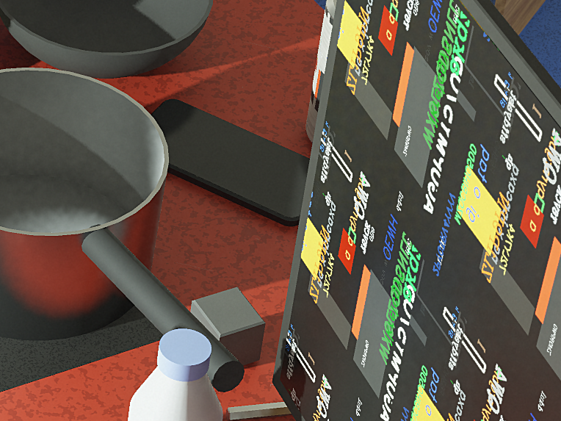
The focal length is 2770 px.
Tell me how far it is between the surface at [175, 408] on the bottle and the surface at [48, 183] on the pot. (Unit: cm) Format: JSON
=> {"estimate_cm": 38}
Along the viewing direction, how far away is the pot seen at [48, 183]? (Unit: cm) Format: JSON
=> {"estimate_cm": 193}
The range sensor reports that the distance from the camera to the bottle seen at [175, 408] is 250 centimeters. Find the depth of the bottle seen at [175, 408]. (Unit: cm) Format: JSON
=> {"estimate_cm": 250}
